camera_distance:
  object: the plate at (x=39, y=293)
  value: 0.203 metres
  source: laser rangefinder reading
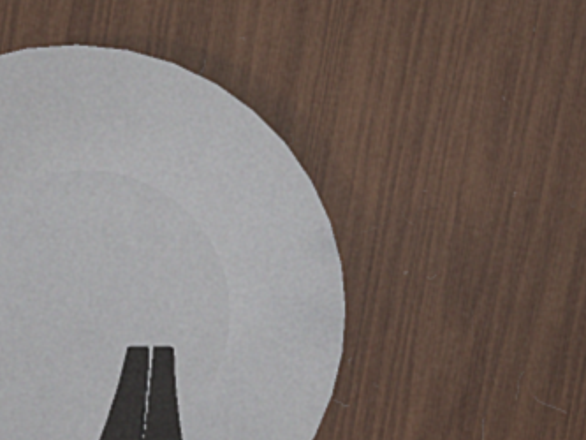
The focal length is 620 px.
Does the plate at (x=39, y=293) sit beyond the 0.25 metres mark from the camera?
No
